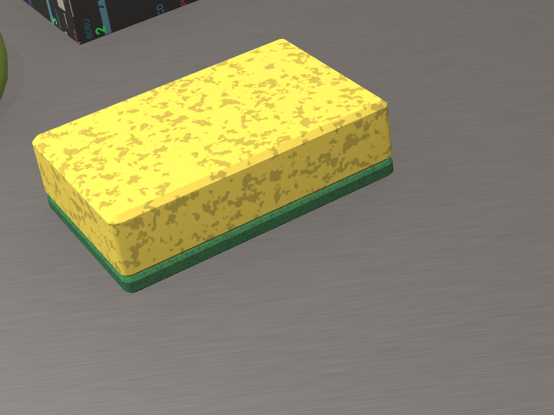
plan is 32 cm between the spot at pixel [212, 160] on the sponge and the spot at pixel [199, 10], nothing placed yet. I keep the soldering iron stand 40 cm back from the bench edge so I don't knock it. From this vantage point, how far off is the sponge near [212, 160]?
It's roughly 40.5 cm from the lens.
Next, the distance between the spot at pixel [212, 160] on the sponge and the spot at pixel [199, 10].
The distance is about 18.9 cm.
